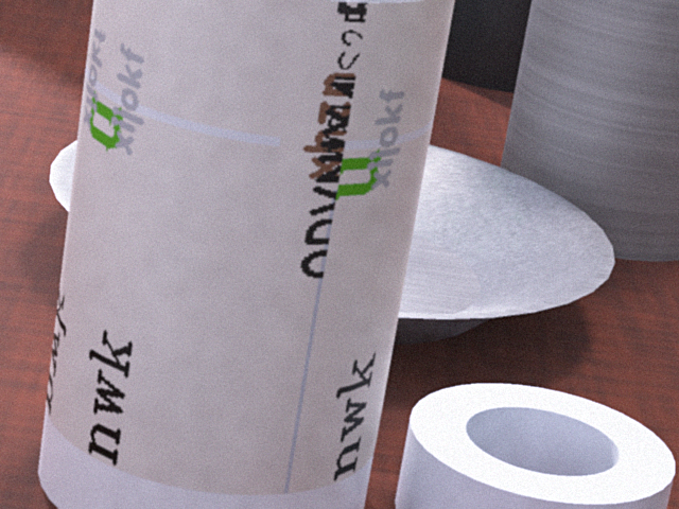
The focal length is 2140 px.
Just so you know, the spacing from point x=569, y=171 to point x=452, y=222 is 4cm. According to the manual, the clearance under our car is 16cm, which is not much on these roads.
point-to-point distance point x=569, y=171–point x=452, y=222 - 4cm
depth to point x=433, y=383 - 50cm
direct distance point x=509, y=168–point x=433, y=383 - 14cm
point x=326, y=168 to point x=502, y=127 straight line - 34cm
